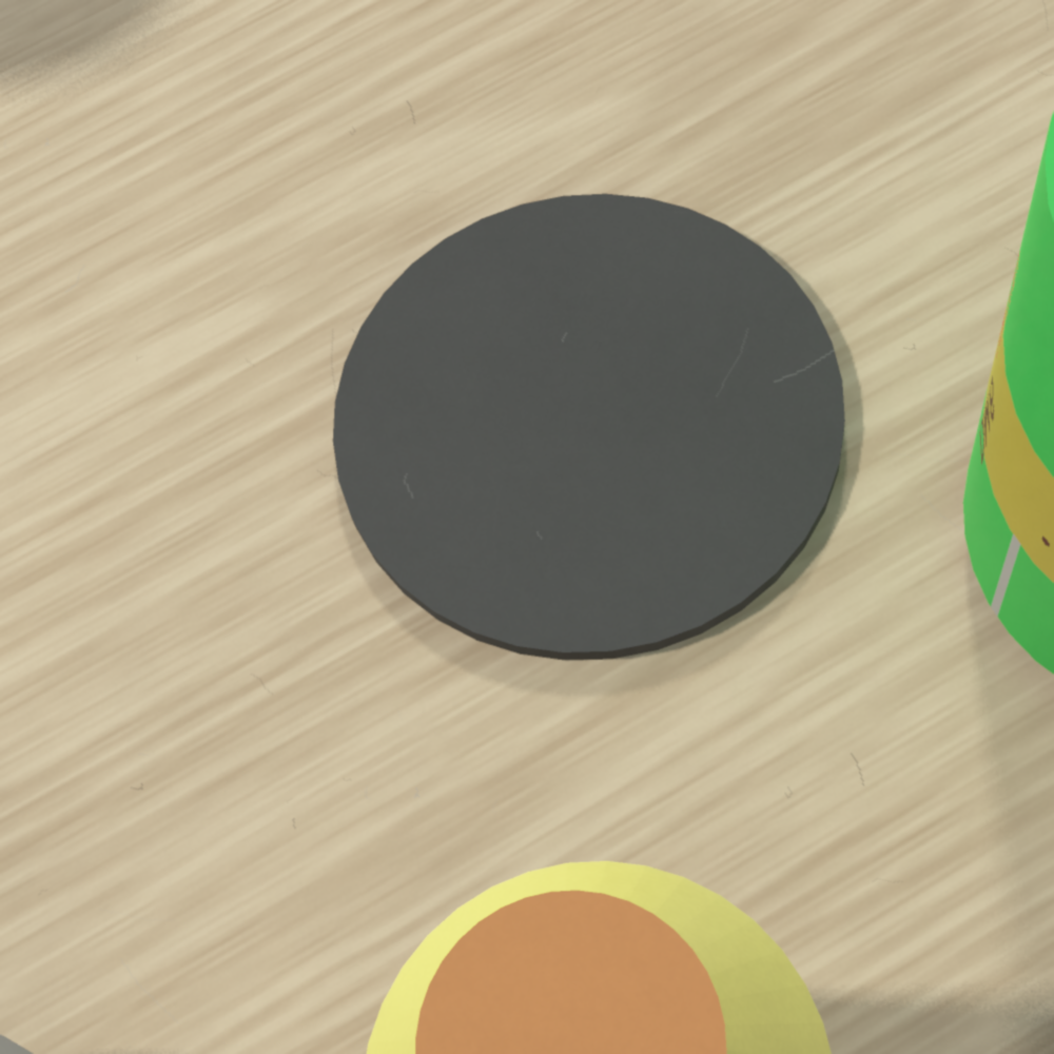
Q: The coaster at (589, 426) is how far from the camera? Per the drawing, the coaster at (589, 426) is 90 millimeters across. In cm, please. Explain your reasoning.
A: True span = 9.0 cm, as given
Opposite edges: (333, 427), (843, 427)
Span in the image = 843 − 333 = 510 px
Focal length ≈ 1970 px
Distance from the camera = focal length × true span / span in the image = 1970 × 9.0 / 510 = 34.8 cm
